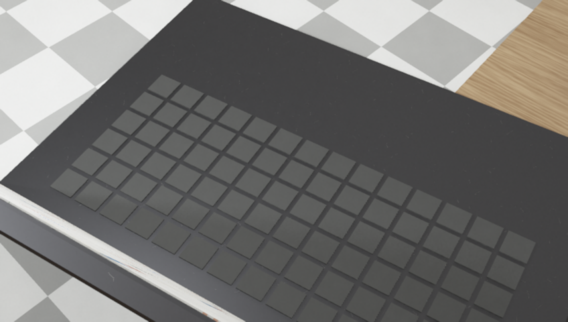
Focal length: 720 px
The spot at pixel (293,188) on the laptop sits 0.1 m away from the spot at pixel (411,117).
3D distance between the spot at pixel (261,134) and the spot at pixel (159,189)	0.08 m.
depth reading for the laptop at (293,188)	0.45 m.
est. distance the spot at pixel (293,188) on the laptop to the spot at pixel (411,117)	0.1 m.
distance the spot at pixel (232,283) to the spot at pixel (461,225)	0.14 m.
